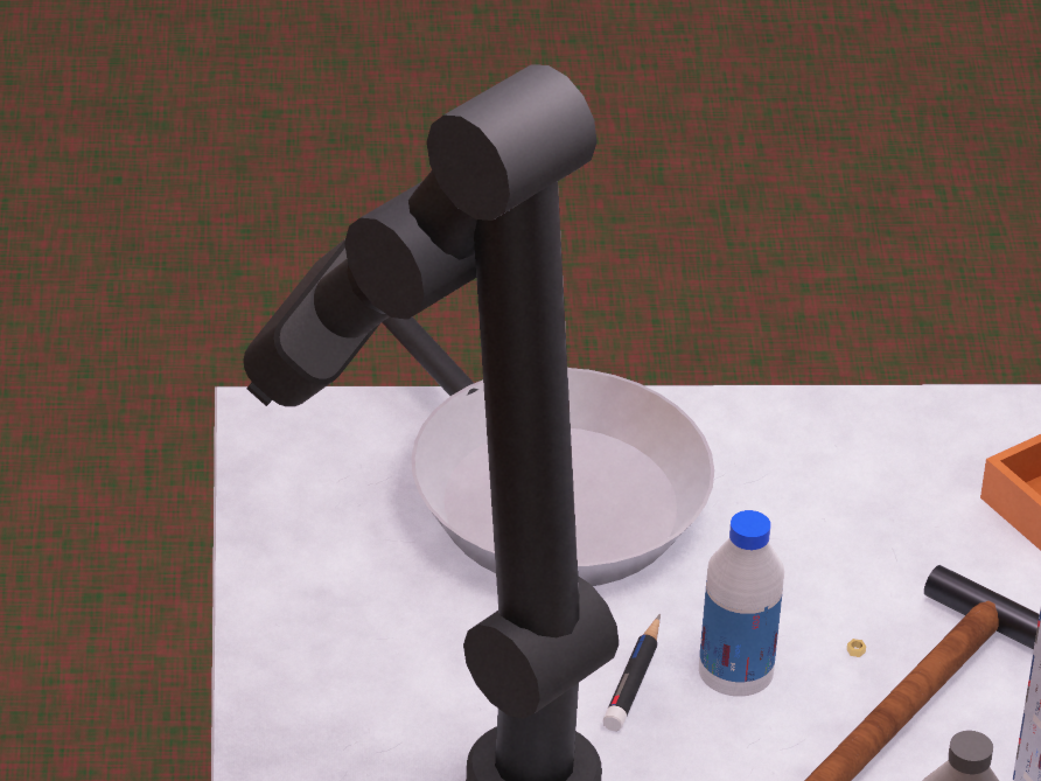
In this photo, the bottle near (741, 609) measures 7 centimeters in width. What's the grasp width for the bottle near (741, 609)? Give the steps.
True size = 7.0 cm (your figure)
No estimate is needed, so the answer is 7.0 cm.
